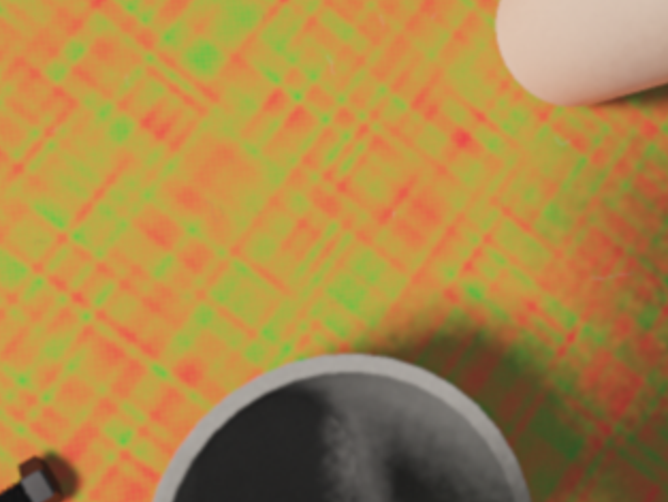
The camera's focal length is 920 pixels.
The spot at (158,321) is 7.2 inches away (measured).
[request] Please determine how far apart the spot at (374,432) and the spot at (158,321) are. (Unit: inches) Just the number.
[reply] 1.9
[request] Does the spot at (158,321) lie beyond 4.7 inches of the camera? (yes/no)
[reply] Yes
